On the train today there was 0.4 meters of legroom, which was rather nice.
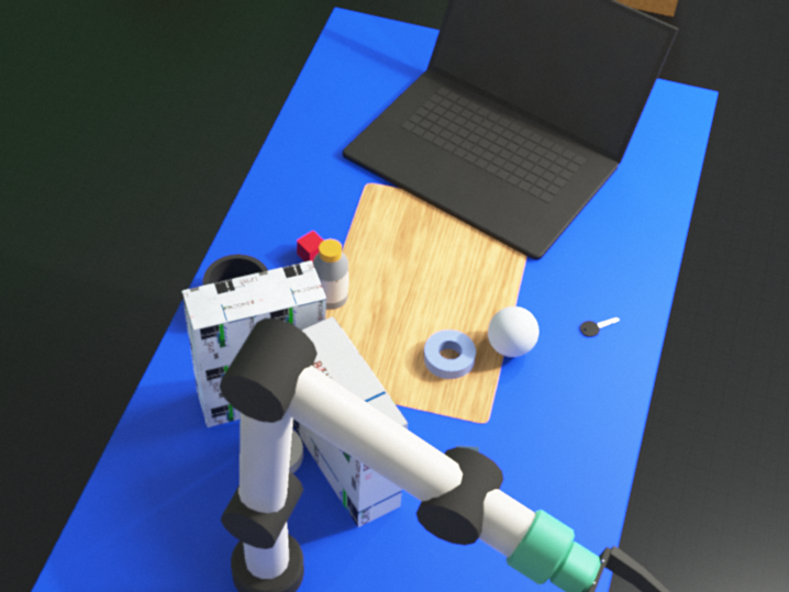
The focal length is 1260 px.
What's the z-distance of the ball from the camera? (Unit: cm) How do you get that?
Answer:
Real size ≈ 6.4 cm
Edges: (488, 331), (537, 331)
Size in pixels = 537 - 488 = 49 px
Distance = focal length * real size / size in pixels = 1260 * 6.4 / 49 = 164.6 cm
